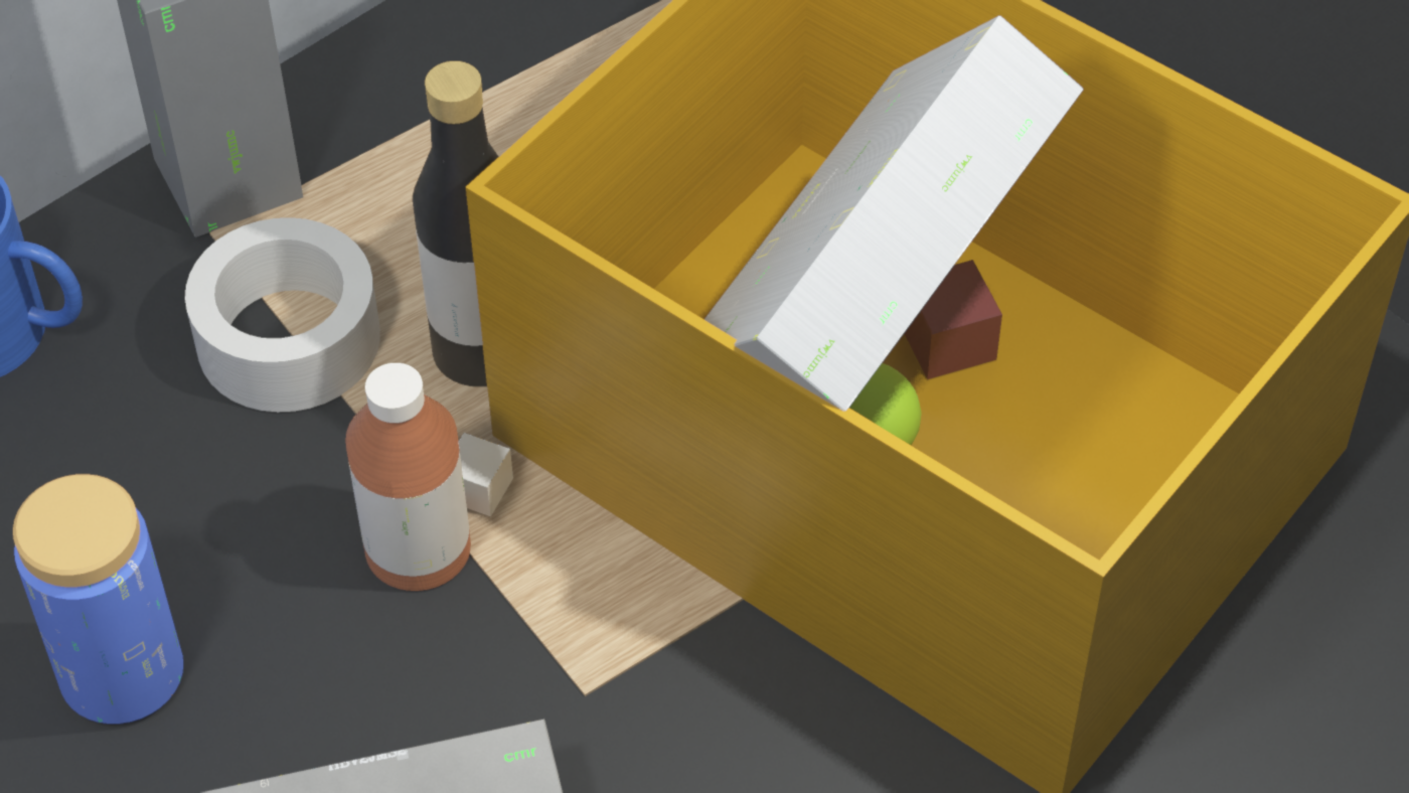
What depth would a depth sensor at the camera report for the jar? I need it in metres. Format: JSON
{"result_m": 1.46}
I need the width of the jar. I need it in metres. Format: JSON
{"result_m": 0.07}
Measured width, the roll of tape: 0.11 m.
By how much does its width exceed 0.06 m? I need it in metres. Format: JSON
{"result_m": 0.05}
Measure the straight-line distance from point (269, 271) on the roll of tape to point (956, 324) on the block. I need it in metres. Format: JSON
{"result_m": 0.43}
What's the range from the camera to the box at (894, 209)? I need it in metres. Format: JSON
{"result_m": 1.46}
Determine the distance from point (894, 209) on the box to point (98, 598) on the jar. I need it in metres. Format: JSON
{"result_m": 0.46}
